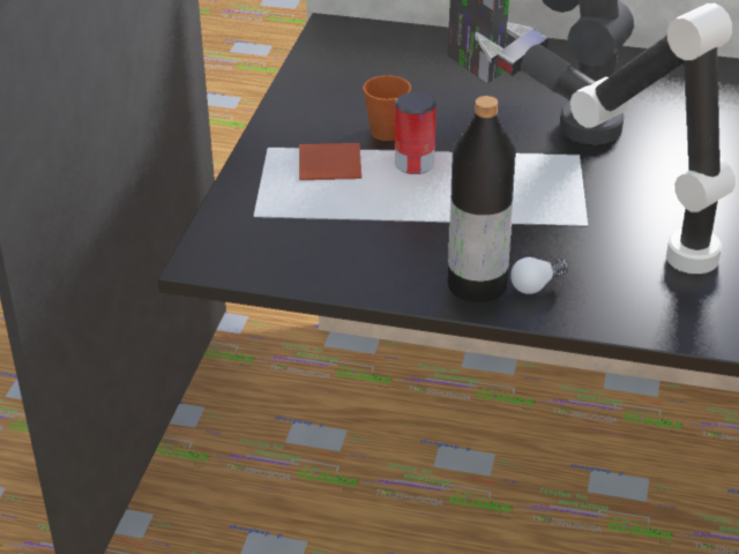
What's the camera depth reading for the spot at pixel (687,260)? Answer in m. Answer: Along the camera's viewing axis, the spot at pixel (687,260) is 2.07 m out.
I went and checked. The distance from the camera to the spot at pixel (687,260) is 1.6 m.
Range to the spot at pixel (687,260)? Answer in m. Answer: The camera sees the spot at pixel (687,260) at a depth of 1.6 m.
